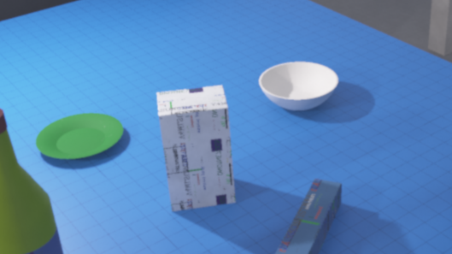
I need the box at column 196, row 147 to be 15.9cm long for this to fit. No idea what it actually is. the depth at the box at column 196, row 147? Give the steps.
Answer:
True size ≈ 17.5 cm
Edge pixels: (190, 89), (205, 206)
Size in the image = √((205 − 190)² + (206 − 89)²) = 118 px
Focal length ≈ 720 px
Depth = focal length × true size ÷ size in the image = 720 × 17.5 ÷ 118 = 106.8 cm
